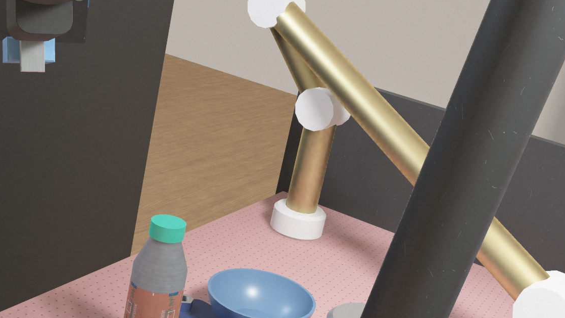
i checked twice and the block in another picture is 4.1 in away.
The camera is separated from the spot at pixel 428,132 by 44.8 in.
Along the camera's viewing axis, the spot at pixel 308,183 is 42 in out.
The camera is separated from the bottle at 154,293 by 26.7 in.
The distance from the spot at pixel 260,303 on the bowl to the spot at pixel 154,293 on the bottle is 8.1 in.
